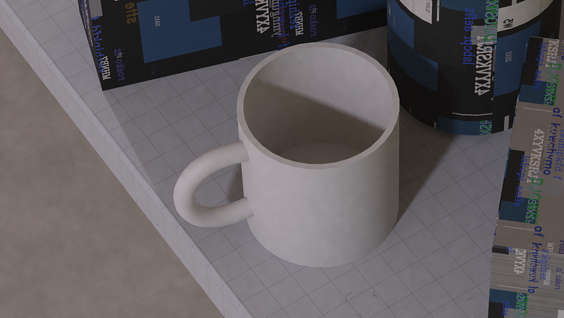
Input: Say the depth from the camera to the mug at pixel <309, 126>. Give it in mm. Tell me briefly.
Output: Maybe 1160 mm.
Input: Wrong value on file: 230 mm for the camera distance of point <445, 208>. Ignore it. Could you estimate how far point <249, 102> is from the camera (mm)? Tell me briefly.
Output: The depth is 1110 mm.
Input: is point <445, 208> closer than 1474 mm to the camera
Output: yes
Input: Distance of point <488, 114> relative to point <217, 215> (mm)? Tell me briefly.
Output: I get 145 mm.
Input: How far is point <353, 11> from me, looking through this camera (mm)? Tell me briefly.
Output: The camera is 1204 mm from point <353, 11>.
